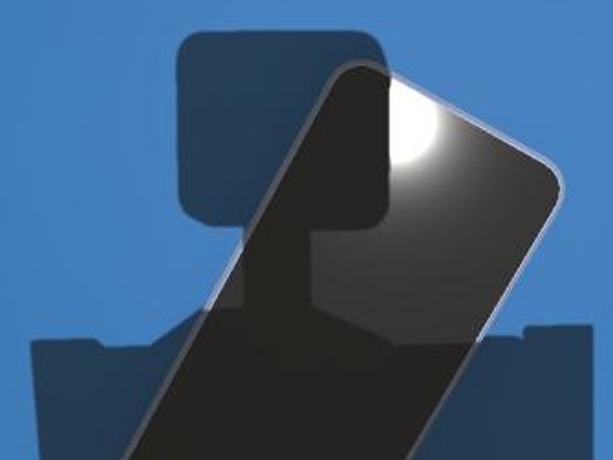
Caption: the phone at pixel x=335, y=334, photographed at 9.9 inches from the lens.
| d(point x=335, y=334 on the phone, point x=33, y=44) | 5.9 inches |
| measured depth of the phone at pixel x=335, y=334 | 9.9 inches |
